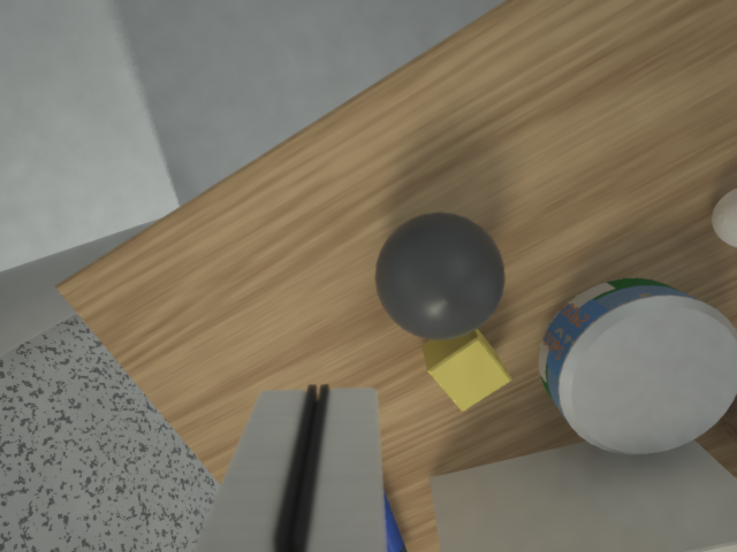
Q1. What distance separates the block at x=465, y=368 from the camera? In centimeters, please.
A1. 20.2

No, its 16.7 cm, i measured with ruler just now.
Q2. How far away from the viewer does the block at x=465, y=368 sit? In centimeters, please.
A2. 16.7

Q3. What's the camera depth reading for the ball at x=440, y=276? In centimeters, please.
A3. 13.3

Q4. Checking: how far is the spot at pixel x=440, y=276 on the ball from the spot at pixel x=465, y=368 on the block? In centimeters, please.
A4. 5.2

